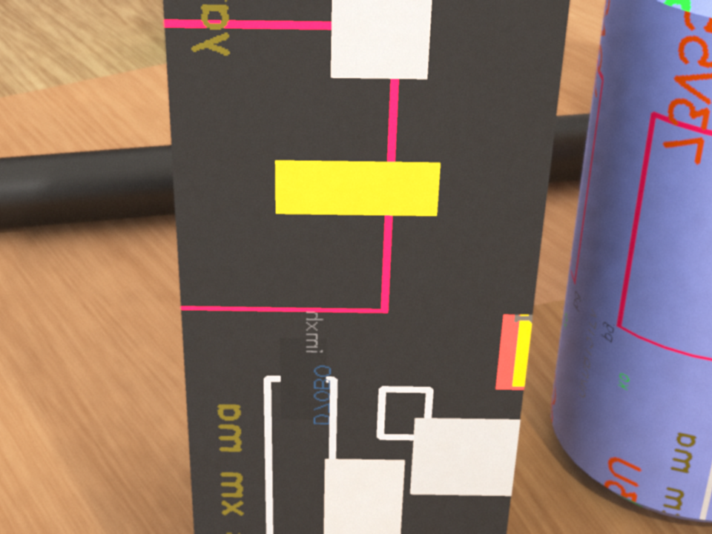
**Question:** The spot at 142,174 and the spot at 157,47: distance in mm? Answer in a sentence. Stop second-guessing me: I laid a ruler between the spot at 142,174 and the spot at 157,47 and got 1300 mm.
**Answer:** I get 1300 mm.

